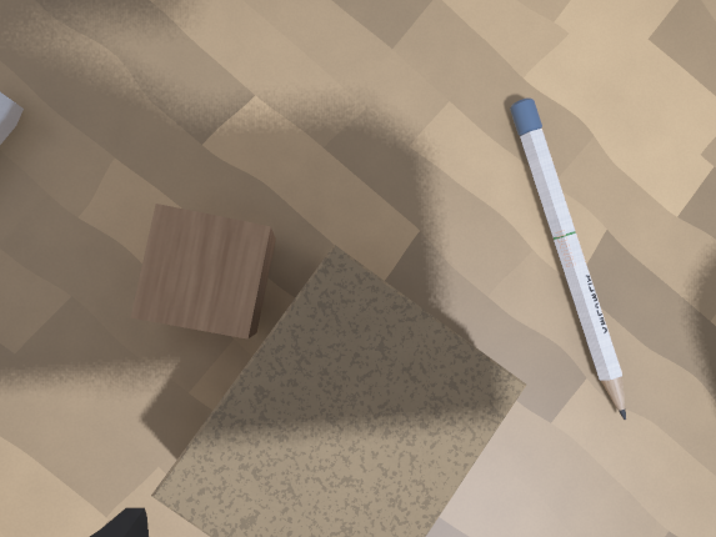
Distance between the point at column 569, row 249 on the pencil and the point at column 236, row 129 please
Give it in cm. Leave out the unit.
12.3
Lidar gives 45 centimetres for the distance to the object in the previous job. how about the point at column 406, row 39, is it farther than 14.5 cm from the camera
yes
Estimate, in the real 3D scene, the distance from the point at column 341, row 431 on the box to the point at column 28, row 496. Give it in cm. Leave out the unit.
10.9
